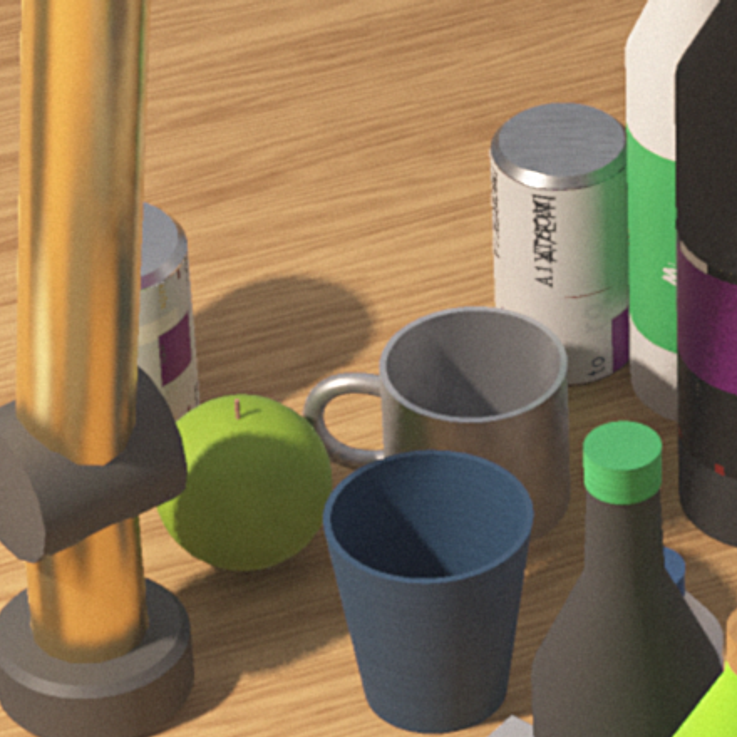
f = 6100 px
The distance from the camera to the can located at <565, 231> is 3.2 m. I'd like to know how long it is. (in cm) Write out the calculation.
Distance ≈ 320.0 cm, as given
Edge pixels: (558, 102), (562, 342)
Size in the image = √((562 - 558)² + (342 - 102)²) = 240 px
True size = distance × size in the image / focal length = 320.0 × 240 / 6100 = 12.6 cm
